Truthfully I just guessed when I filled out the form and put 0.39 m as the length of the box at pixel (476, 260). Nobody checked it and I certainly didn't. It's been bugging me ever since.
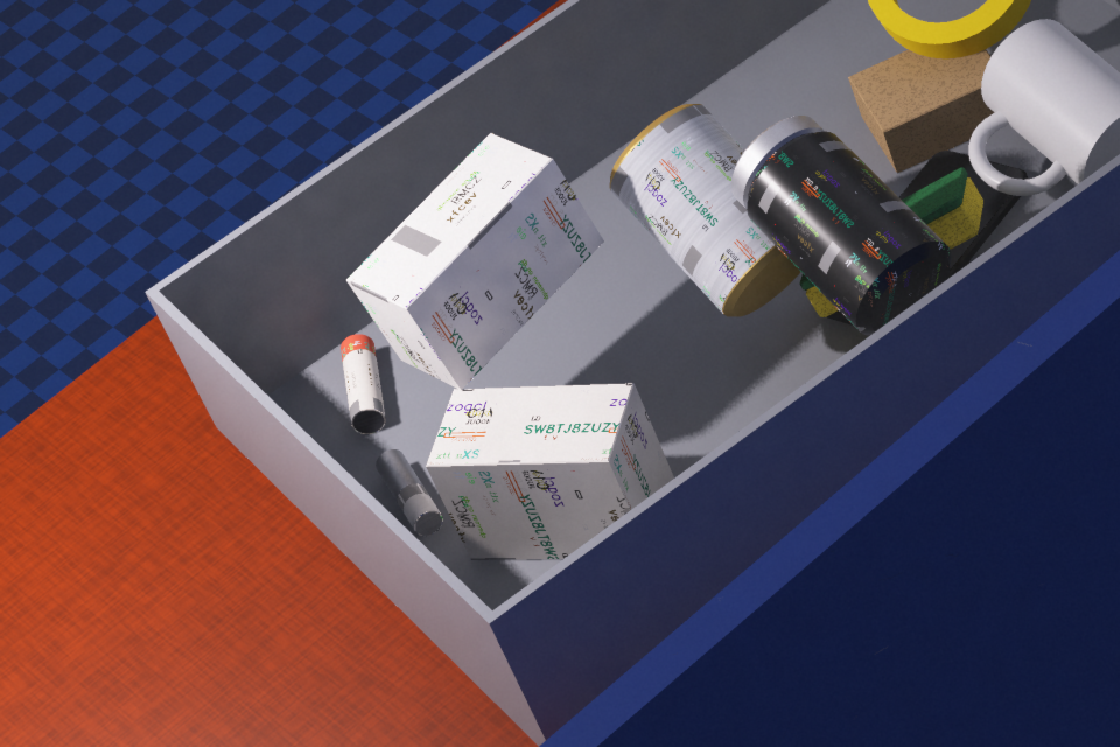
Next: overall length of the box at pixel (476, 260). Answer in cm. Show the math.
Distance ≈ 235.4 cm
Edges: (392, 347), (561, 173)
Size in pixels = √((561 − 392)² + (347 − 173)²) = 243 px
Focal length ≈ 4070 px
Actual size = distance × size in pixels / focal length = 235.4 × 243 / 4070 = 14.1 cm
